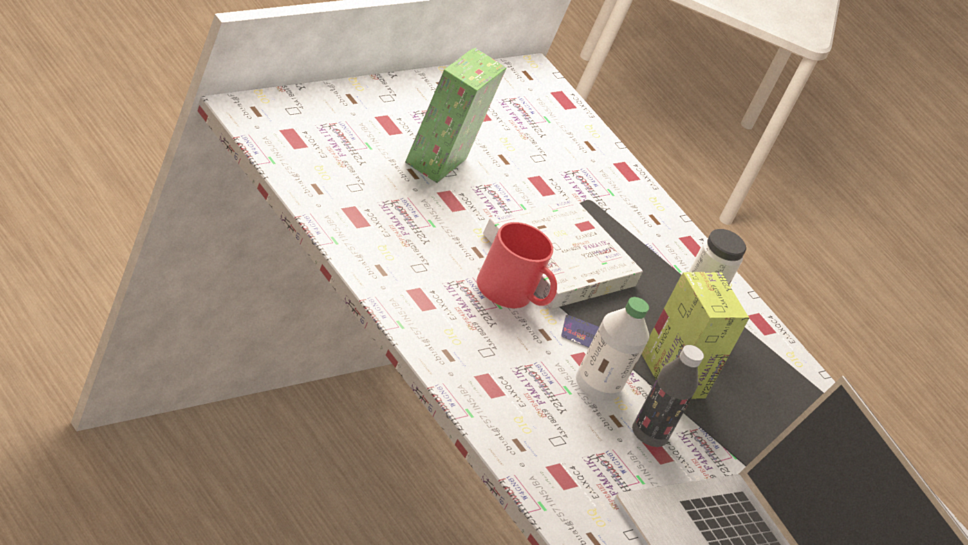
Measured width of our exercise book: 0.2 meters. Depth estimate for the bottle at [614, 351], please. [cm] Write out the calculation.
Actual span ~ 6.8 cm
Edge pixels: (594, 336), (638, 358)
Apparent span = sqrt((638 - 594)**2 + (358 - 336)**2) = 49 px
Focal length ~ 2660 px
Distance = focal length * actual span / apparent span = 2660 * 6.8 / 49 = 369.1 cm
